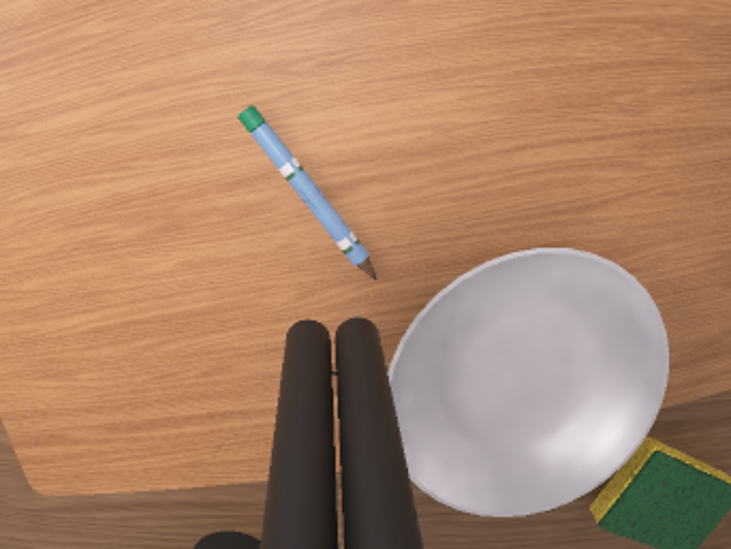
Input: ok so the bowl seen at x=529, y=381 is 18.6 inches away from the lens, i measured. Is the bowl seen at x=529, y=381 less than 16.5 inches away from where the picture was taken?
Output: Nope.
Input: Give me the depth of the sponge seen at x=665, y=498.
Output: 19.2 inches.
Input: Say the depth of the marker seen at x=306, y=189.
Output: 16.1 inches.
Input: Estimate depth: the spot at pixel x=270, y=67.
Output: 15.7 inches.
